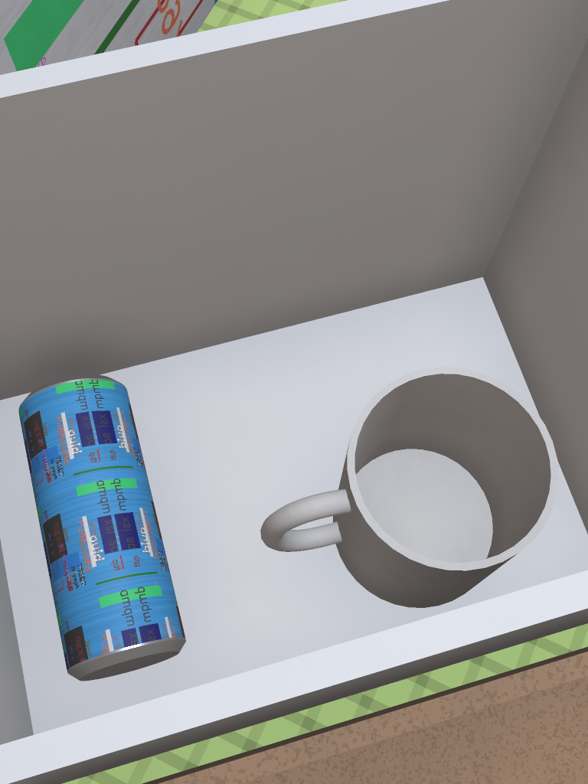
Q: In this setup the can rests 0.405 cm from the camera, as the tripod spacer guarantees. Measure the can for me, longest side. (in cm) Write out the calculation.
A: 0.405 cm can't be right, so I'll go by the picture.
Depth: about 40.5 cm
Opposite edges: (64, 378), (129, 671)
Span in pixels = sqrt((129 - 64)^2 + (671 - 378)^2) = 300 px
Focal length: about 890 px
True span = depth * span in pixels / focal length = 40.5 * 300 / 890 = 13.7 cm
